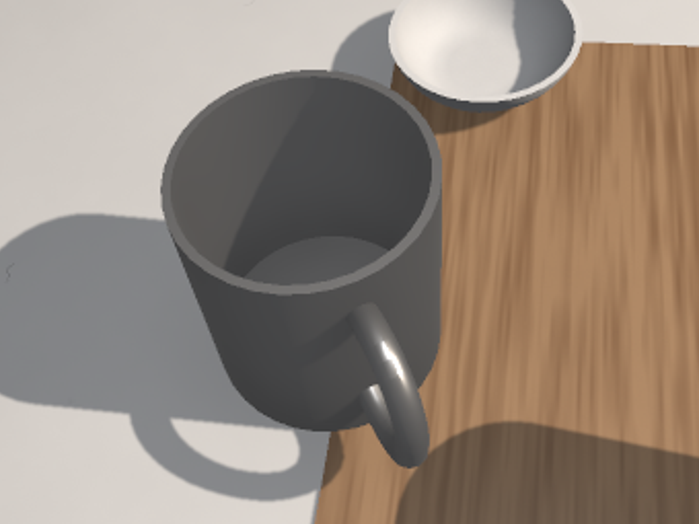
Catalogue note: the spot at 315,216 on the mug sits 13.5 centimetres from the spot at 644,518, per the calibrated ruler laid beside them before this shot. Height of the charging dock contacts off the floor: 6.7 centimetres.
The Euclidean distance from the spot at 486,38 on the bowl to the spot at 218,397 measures 17.7 centimetres.
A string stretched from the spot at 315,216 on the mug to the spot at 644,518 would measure 13.5 centimetres.
